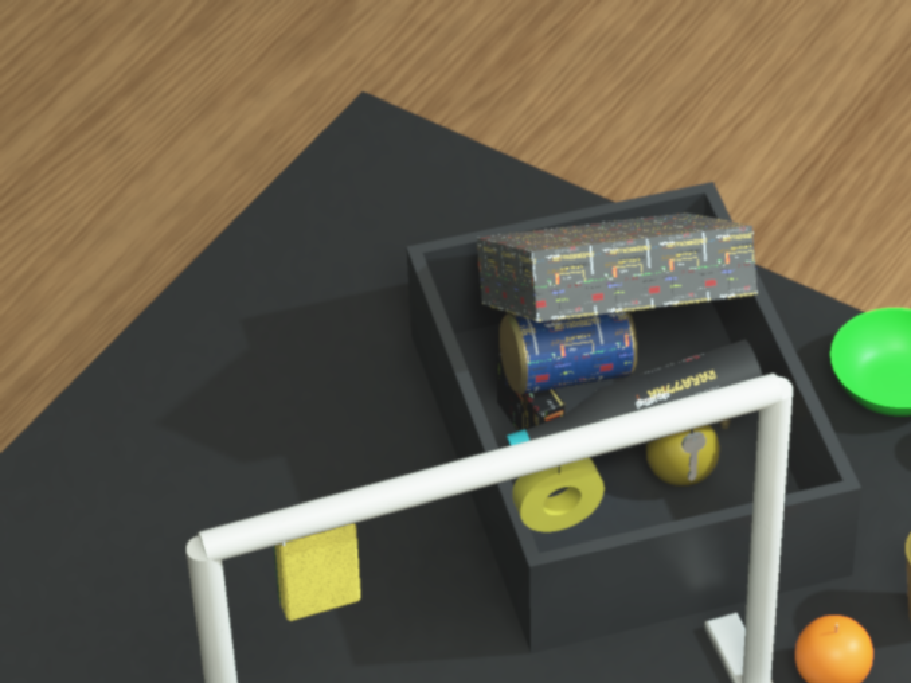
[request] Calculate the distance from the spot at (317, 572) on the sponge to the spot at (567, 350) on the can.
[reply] Approximately 0.5 m
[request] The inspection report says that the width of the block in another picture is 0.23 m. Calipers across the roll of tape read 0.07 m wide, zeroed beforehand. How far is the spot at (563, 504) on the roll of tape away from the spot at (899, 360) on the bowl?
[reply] Approximately 0.64 m
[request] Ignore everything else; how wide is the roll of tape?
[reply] 0.07 m
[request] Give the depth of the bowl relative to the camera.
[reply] Approximately 3.09 m
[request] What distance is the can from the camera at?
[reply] Approximately 2.93 m
